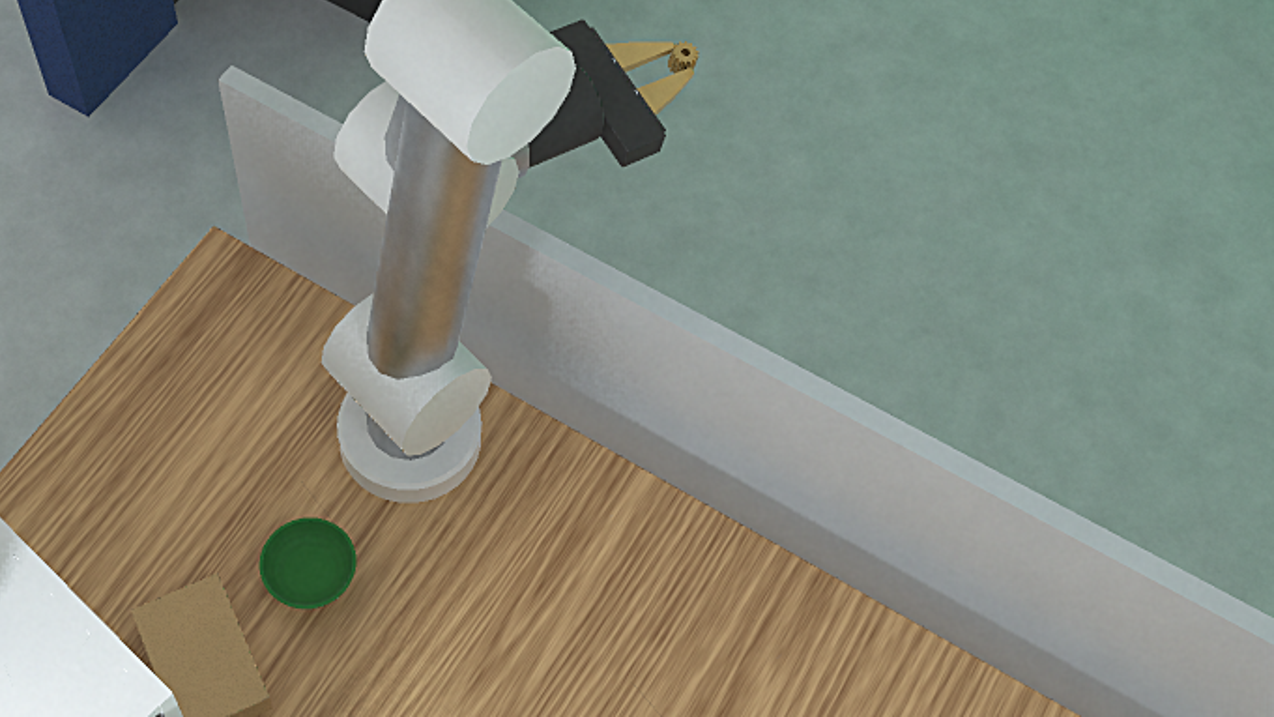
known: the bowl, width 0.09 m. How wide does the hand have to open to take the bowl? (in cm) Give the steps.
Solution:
True size = 9.0 cm (as stated)
No estimate is needed, so the answer is 9.0 cm.
